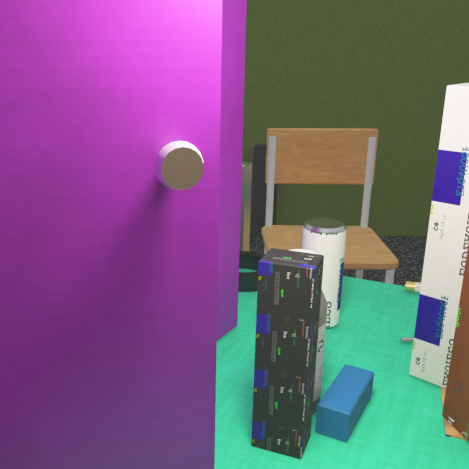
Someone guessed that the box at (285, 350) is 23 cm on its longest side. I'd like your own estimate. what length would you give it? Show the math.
Distance from the camera ≈ 51.1 cm
Edges: (276, 452), (291, 250)
Size in the image = √((291 − 276)² + (452 − 250)²) = 203 px
Focal length ≈ 600 px
True size = distance from the camera × size in the image / focal length = 51.1 × 203 / 600 = 17.3 cm
